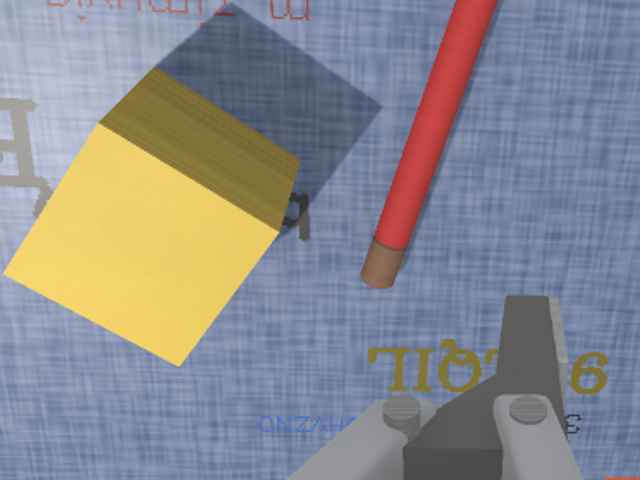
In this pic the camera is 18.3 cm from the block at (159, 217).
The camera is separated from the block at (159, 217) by 18.3 cm.
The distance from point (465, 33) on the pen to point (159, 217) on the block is 7.9 cm.
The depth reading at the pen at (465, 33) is 19.1 cm.
